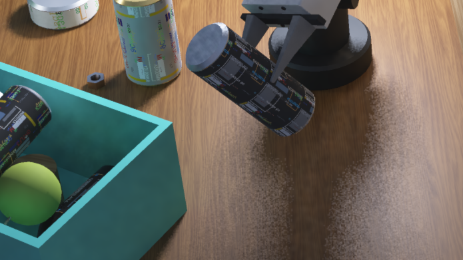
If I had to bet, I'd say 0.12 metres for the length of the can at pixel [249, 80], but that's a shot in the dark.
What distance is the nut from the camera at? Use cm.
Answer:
167 cm from the camera.
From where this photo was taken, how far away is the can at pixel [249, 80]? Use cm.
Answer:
132 cm or so.
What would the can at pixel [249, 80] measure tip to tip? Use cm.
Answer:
Around 14 cm, longest side.
